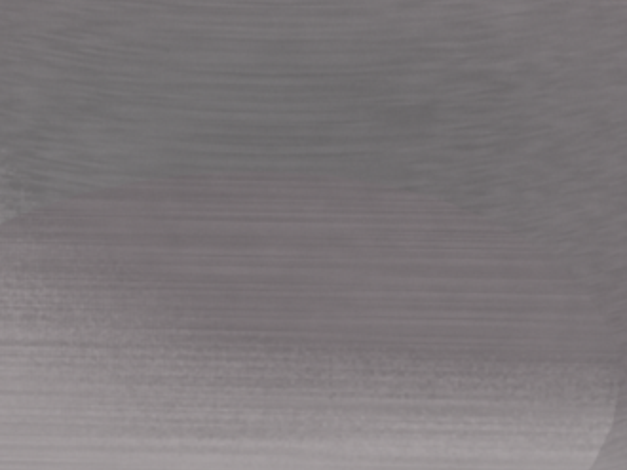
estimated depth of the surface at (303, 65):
25.6 in
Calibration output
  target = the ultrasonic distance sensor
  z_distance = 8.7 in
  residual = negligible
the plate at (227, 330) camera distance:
23.7 in
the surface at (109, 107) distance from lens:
25.4 in
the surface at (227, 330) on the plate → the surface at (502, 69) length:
2.8 in
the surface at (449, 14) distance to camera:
25.6 in
